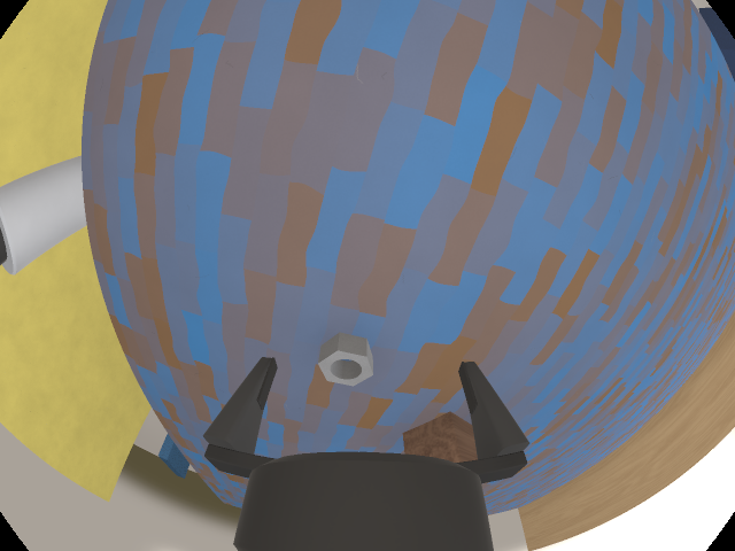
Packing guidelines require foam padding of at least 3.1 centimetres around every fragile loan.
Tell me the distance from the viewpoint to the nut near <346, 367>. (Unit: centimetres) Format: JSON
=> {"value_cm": 14.5}
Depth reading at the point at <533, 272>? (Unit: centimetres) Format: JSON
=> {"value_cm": 12.1}
